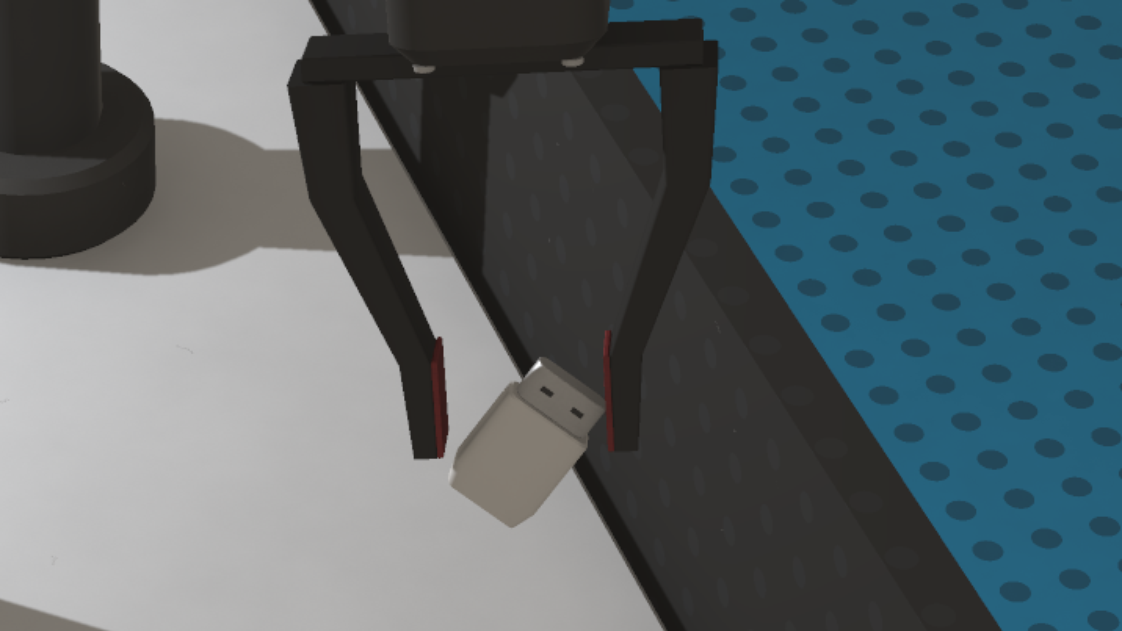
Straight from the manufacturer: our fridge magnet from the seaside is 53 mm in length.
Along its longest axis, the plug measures 39 mm.
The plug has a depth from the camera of 970 mm.
